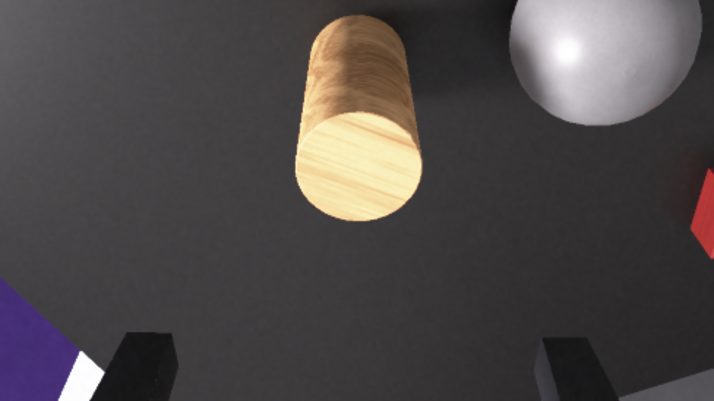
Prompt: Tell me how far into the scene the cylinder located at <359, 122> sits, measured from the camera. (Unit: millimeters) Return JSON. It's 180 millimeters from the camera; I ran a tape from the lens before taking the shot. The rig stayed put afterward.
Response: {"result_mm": 180}

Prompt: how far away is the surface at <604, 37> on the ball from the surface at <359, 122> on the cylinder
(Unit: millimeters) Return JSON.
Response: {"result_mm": 73}

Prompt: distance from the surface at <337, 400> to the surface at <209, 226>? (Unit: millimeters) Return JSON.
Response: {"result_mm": 126}

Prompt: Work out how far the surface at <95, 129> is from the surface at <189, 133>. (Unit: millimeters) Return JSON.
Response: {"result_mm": 37}

